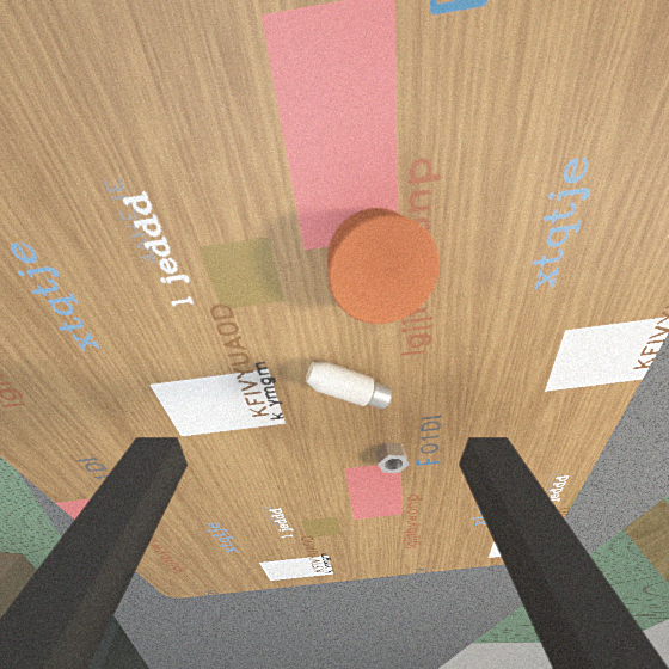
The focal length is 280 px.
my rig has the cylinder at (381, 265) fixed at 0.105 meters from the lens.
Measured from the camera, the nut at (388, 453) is 0.189 meters away.
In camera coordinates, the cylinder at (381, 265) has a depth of 0.105 meters.
